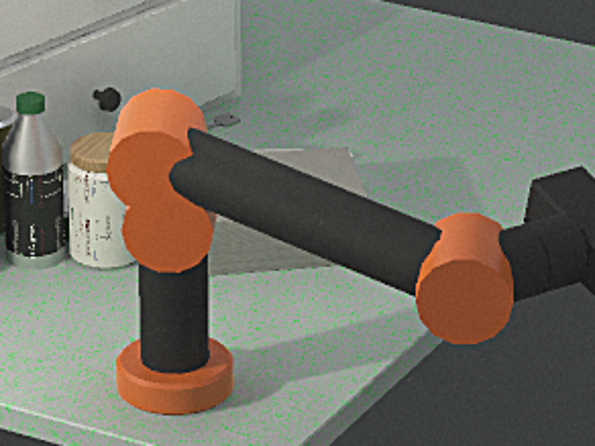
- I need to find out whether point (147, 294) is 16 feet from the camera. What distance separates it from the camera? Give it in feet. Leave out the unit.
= 12.8
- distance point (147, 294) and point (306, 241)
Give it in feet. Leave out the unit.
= 0.7
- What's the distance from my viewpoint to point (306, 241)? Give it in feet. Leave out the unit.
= 12.3
